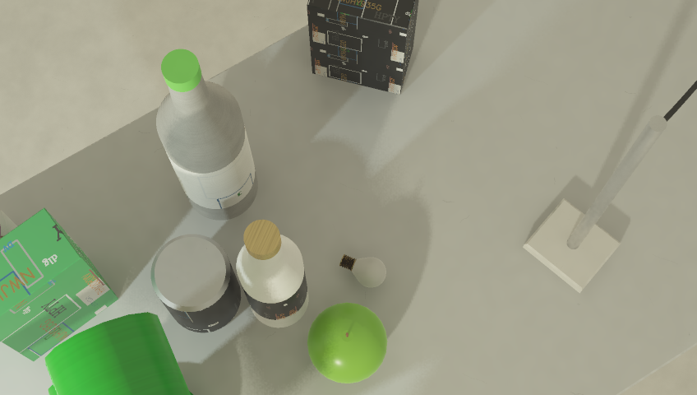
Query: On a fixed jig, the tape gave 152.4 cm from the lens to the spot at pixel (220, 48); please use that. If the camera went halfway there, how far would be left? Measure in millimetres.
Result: 762 mm
